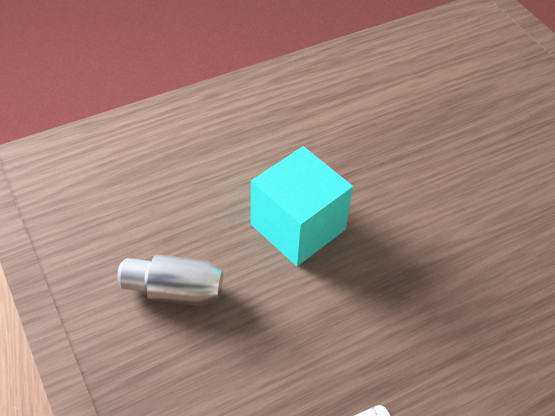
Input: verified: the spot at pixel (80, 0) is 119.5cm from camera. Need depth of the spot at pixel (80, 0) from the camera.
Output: 119.5cm.
